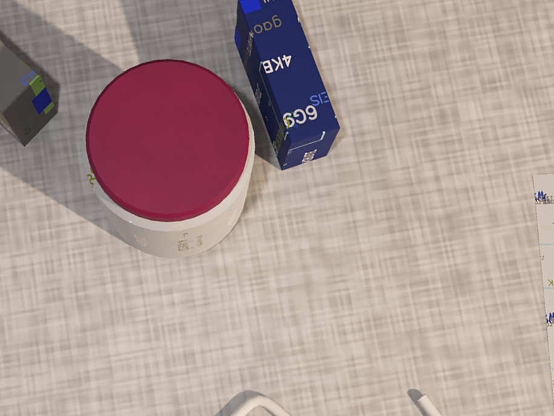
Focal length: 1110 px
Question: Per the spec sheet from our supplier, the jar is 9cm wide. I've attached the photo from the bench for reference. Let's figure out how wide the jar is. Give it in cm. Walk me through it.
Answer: Real size = 9.0 cm, as given
There's nothing to calculate: the width is 9.0 cm.
